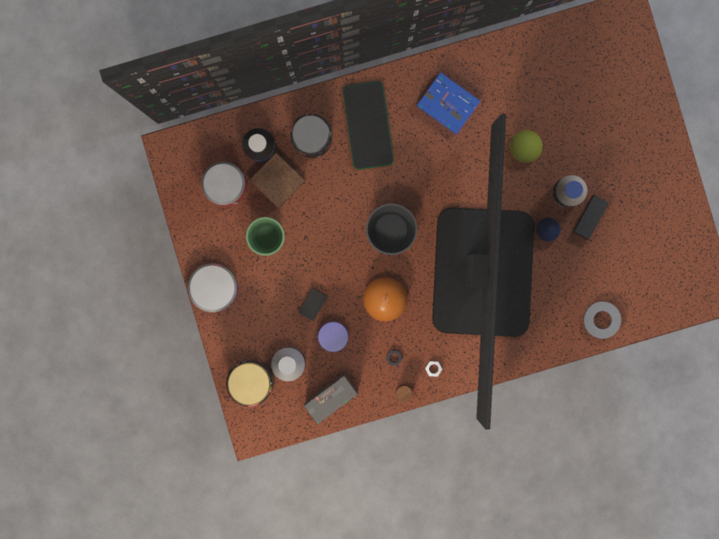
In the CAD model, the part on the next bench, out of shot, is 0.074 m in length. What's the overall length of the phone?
0.15 m
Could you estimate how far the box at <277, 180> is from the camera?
4.43 m
